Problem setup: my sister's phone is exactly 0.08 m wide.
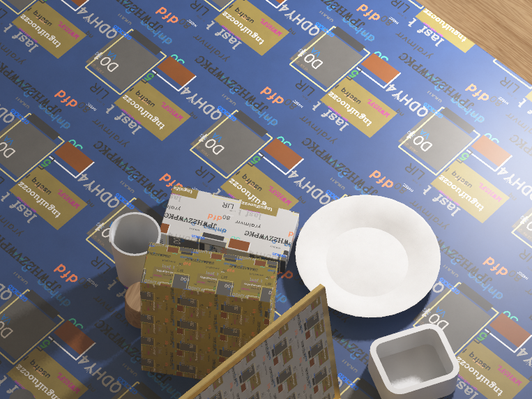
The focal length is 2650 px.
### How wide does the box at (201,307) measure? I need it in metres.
0.16 m

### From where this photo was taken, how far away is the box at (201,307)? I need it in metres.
3.19 m

